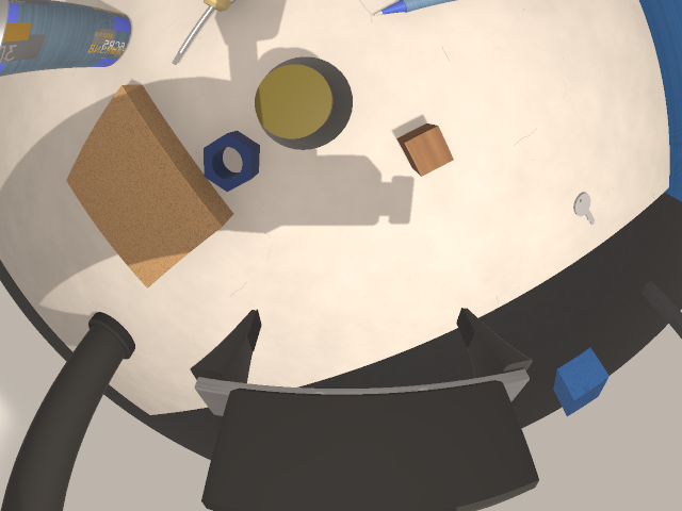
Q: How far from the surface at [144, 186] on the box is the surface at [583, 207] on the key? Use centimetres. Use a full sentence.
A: A string stretched from the surface at [583, 207] on the key to the surface at [144, 186] on the box would measure 41.6 cm.
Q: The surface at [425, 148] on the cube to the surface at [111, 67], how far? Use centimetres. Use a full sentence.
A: Going straight from the surface at [425, 148] on the cube to the surface at [111, 67] covers 28.3 cm.
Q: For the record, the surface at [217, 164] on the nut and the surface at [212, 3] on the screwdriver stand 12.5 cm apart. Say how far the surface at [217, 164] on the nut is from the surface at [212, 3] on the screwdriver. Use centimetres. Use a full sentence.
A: As the crow flies, the surface at [217, 164] on the nut to the surface at [212, 3] on the screwdriver is 12.5 cm.
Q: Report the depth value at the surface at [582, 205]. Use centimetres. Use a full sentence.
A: The distance from the camera to the surface at [582, 205] is 20 cm.
